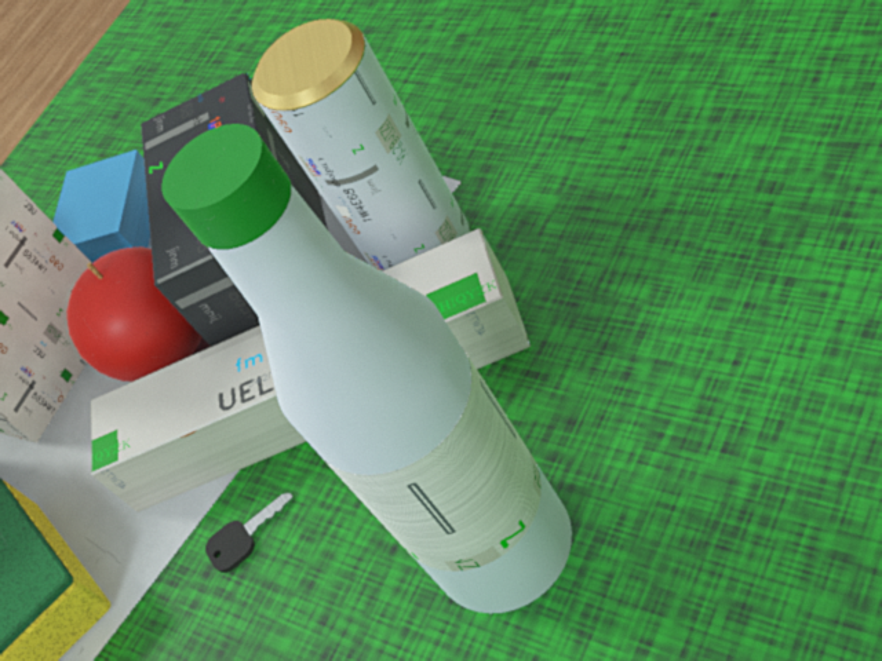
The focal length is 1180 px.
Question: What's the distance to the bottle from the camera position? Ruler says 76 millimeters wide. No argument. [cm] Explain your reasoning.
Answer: Physical size = 7.6 cm (from the question)
Opposite edges: (298, 429), (434, 306)
Size in pixels = √((434 - 298)² + (429 - 306)²) = 183 px
Distance = focal length · physical size / size in pixels = 1180 · 7.6 / 183 = 49.0 cm
